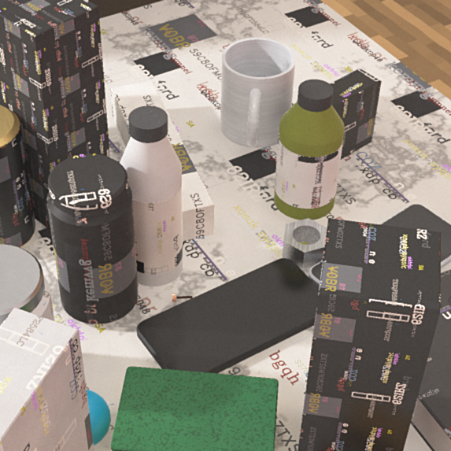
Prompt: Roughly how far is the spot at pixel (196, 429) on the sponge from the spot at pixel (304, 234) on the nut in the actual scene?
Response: 253 millimetres.

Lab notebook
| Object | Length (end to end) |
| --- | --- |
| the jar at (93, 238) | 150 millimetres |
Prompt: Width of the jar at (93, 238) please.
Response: 66 millimetres.

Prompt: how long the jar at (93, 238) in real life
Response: 150 millimetres.

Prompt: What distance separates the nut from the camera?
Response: 923 millimetres.

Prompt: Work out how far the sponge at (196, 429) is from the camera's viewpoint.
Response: 720 millimetres.

